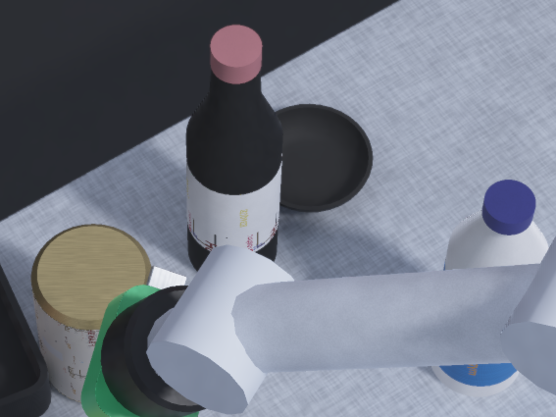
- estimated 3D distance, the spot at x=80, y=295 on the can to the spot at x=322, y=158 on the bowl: 9.9in
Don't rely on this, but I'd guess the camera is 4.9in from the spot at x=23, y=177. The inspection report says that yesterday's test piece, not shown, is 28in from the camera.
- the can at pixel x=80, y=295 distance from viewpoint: 51.9in
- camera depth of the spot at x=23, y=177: 84.7in
